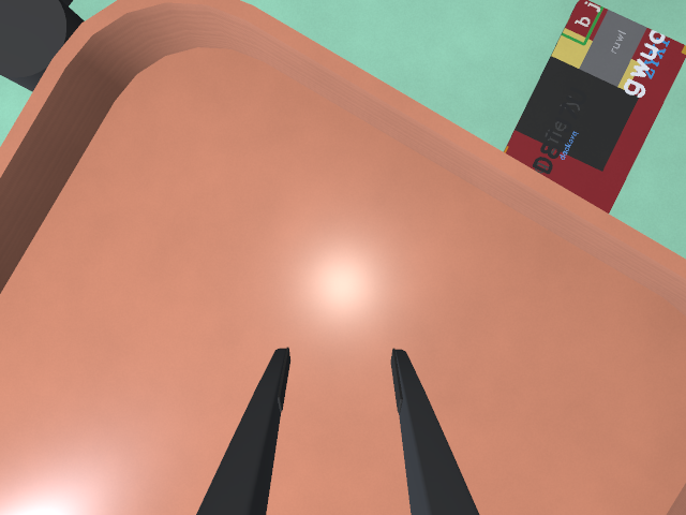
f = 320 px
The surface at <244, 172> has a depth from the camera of 5.6 inches.
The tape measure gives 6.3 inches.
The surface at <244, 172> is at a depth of 6.3 inches.
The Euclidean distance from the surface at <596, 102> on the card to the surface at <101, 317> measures 10.7 inches.
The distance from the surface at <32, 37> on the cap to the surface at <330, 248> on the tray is 6.3 inches.
